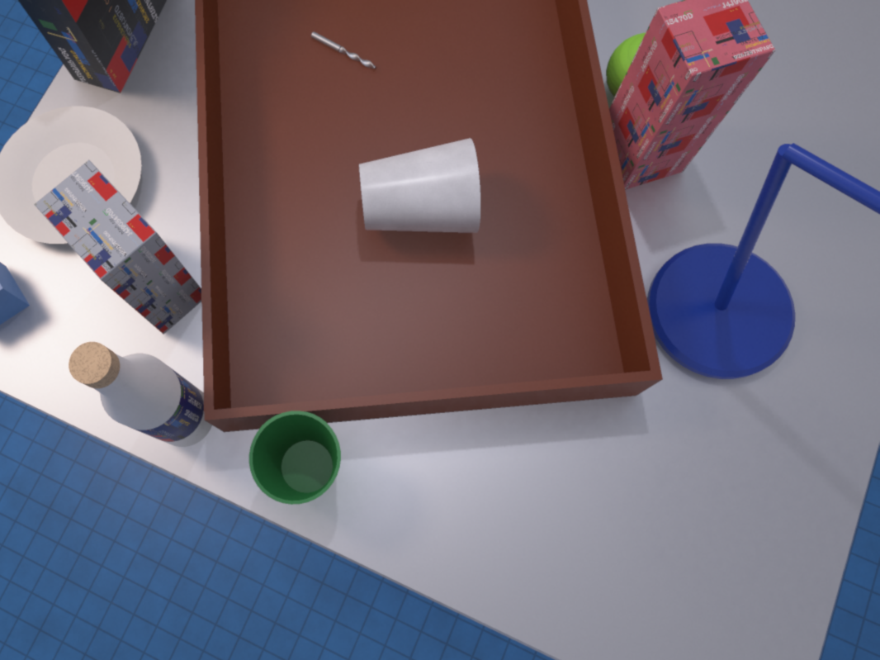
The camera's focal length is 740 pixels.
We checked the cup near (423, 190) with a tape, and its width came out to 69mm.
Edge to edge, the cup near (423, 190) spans 69mm.
